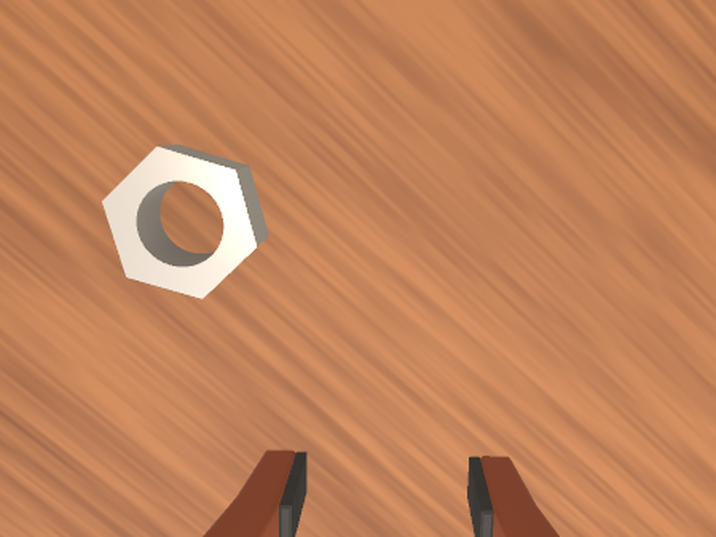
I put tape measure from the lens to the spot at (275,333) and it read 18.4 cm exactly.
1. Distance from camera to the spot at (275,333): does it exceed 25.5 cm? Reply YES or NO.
NO
